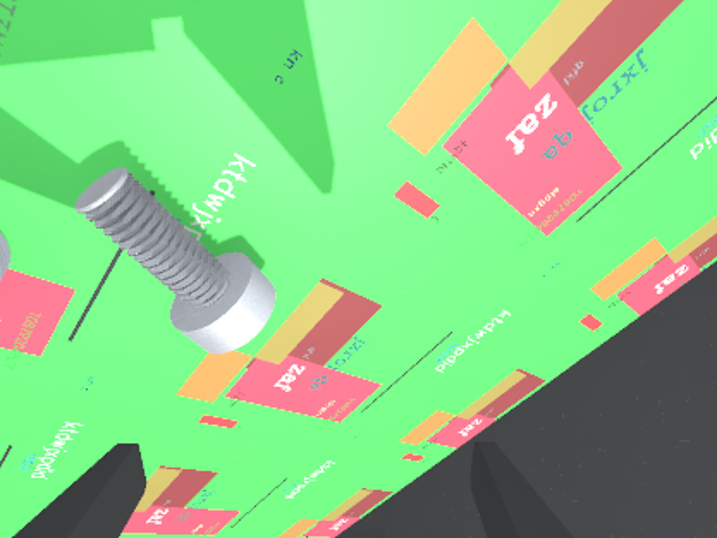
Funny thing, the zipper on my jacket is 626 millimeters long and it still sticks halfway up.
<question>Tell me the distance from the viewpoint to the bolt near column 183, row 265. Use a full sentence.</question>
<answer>The bolt near column 183, row 265 sits 142 millimeters from the camera.</answer>
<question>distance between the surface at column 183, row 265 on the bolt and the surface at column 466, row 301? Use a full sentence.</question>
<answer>A string stretched from the surface at column 183, row 265 on the bolt to the surface at column 466, row 301 would measure 153 millimeters.</answer>
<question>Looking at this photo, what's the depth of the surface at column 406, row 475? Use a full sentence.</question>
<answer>In camera coordinates, the surface at column 406, row 475 has a depth of 364 millimeters.</answer>
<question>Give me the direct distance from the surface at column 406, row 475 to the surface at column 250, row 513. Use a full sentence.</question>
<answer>The surface at column 406, row 475 and the surface at column 250, row 513 are 136 millimeters apart.</answer>
